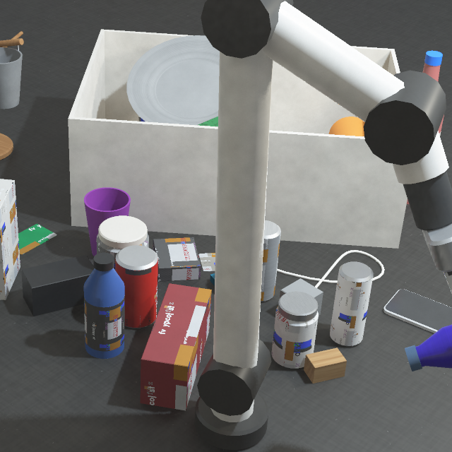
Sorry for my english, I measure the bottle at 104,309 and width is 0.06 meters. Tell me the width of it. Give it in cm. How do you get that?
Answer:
Physical span: about 6.0 cm (your figure)
Answer: 6.0 cm
